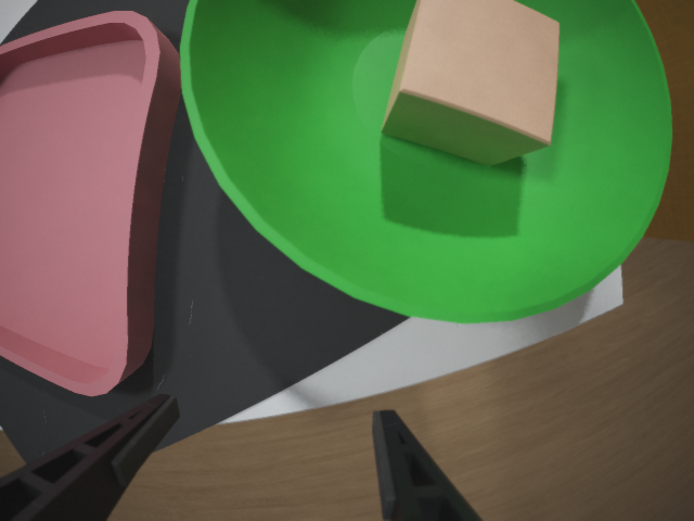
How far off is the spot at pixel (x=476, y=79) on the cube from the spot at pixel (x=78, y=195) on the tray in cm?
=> 19.1
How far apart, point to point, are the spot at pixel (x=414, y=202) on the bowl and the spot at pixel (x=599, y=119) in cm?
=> 9.4
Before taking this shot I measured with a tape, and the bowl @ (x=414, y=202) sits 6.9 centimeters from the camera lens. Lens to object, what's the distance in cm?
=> 6.9
